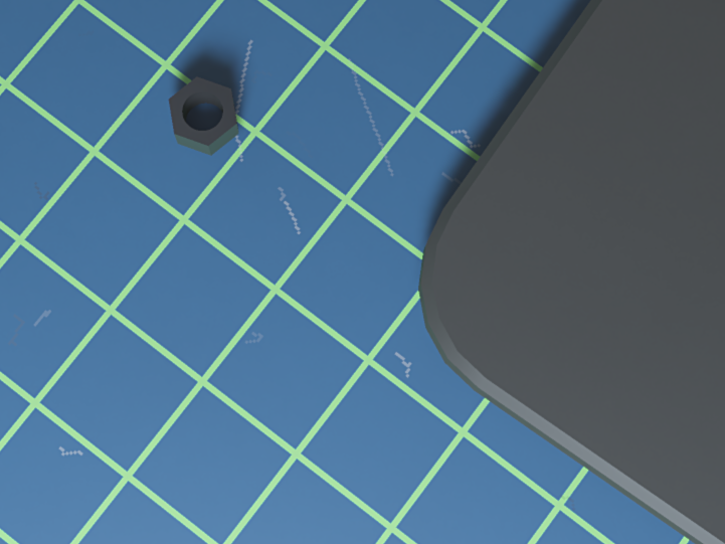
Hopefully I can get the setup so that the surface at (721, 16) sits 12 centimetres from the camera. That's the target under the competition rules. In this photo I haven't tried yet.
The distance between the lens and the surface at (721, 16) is 24 centimetres.
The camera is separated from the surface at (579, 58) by 24 centimetres.
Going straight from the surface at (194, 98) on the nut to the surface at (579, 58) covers 8 centimetres.
